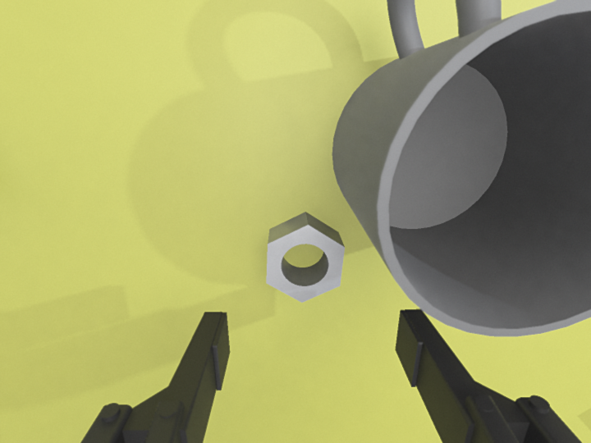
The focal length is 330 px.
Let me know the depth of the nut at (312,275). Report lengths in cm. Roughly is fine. 18
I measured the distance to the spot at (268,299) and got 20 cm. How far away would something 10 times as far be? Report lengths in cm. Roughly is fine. 200
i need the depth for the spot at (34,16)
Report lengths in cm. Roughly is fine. 15
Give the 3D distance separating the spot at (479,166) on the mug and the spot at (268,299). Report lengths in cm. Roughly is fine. 14
